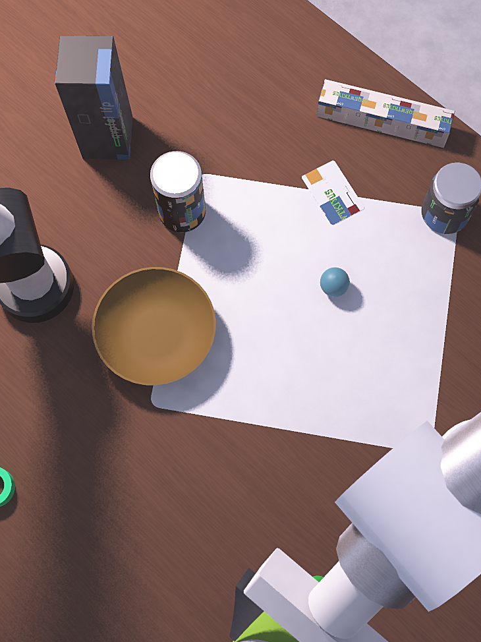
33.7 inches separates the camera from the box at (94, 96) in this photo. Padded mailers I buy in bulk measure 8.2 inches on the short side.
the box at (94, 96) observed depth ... 33.7 inches
